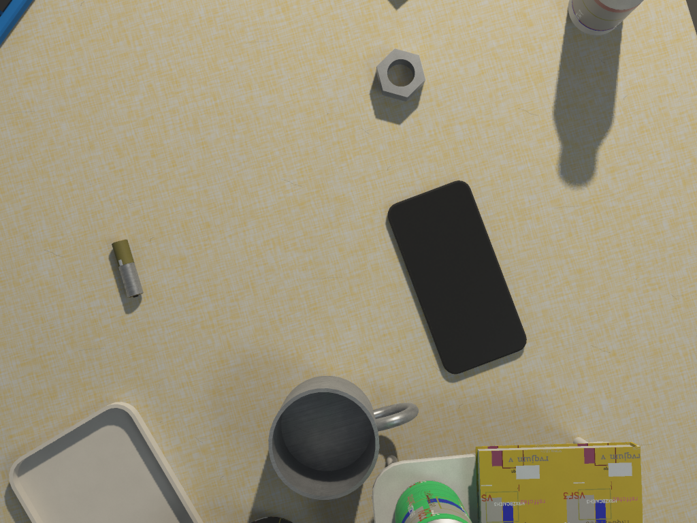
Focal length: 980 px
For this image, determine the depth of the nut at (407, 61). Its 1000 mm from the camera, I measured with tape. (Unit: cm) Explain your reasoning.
Depth = 100.0 cm (as stated)
There's nothing to calculate: the depth is 100.0 cm.
